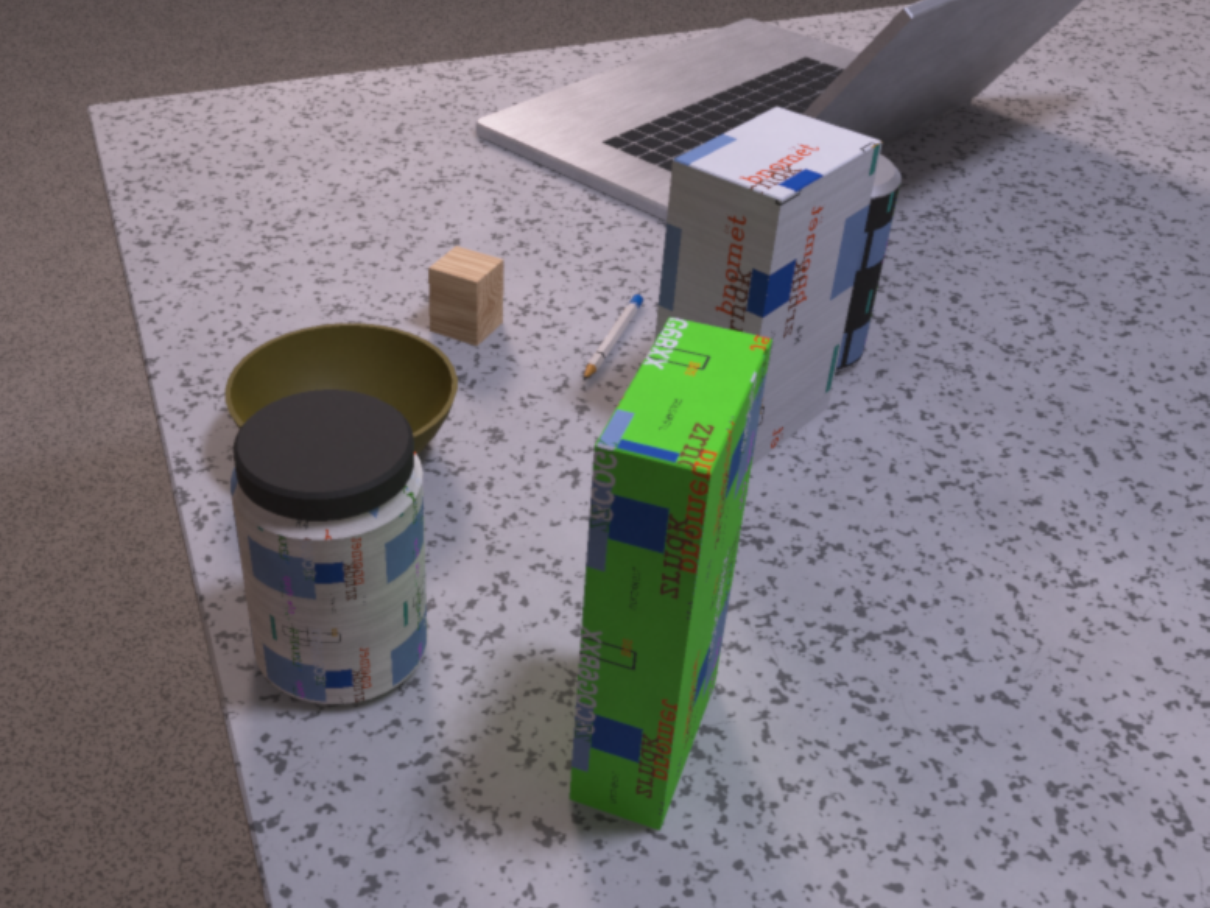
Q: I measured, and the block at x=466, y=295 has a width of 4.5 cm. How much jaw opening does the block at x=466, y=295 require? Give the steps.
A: True size = 4.5 cm (given)
There's nothing to calculate: the width is 4.5 cm.
